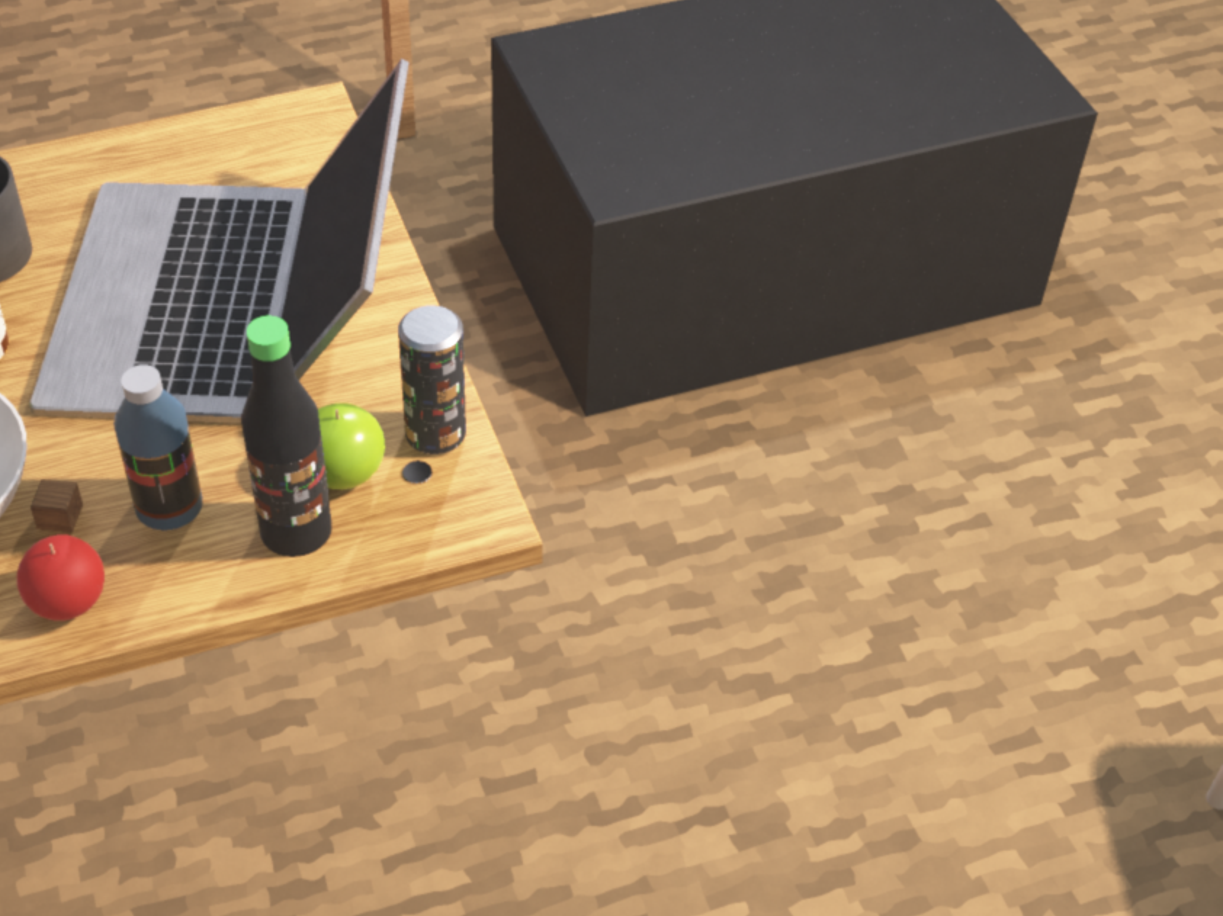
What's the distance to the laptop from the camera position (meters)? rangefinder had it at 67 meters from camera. It looks closer to 1.67 meters, so I'd double-check that 67 meters.
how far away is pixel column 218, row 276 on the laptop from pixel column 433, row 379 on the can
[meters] 0.31 meters
